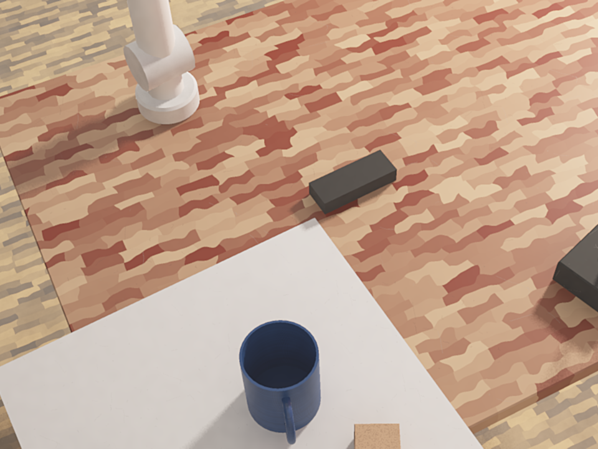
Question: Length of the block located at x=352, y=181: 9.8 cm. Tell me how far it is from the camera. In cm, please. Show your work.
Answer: Actual size = 9.8 cm (your figure)
Edge pixels: (314, 199), (392, 163)
Size in pixels = √((392 - 314)² + (199 - 163)²) = 86 px
Focal length ≈ 910 px
Distance from the camera = focal length × actual size / size in pixels = 910 × 9.8 / 86 = 103.7 cm
